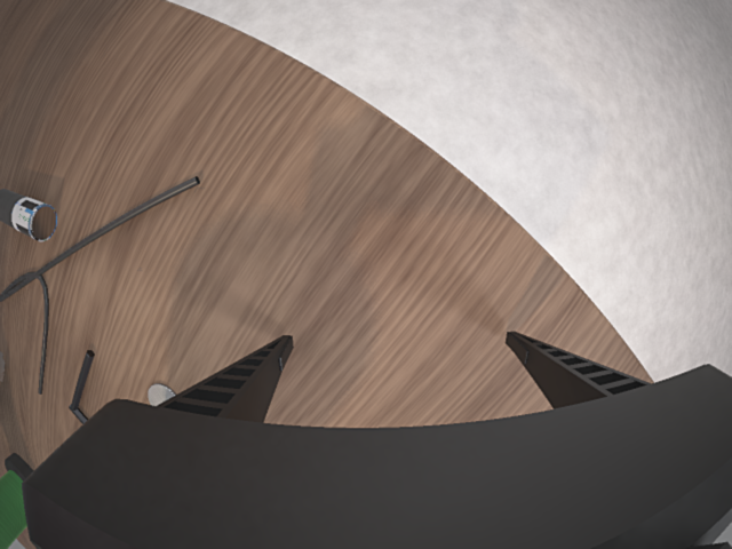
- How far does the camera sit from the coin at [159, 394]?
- Around 13 centimetres.
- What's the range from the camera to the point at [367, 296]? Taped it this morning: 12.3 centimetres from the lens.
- It's 12.3 centimetres away.
